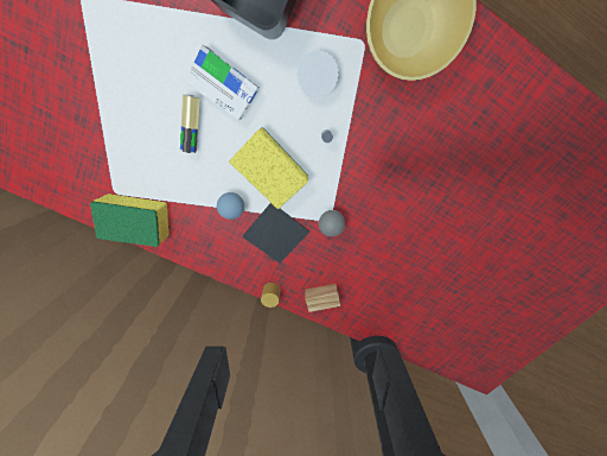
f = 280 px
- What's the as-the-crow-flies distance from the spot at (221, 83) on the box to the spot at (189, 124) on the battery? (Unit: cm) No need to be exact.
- 7 centimeters
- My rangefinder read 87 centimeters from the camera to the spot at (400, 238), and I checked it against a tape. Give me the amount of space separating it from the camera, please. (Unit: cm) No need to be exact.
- 87 centimeters
